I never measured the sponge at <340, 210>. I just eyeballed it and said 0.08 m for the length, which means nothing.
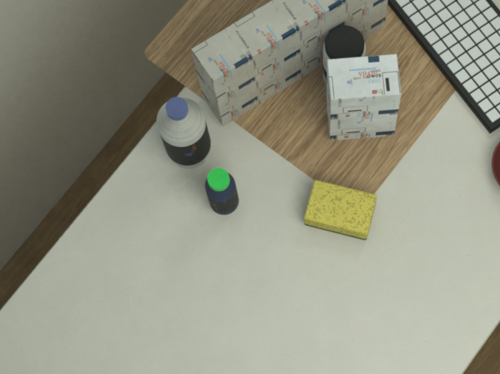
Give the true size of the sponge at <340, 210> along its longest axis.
0.09 m.
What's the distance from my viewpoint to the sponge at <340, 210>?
1.77 m.
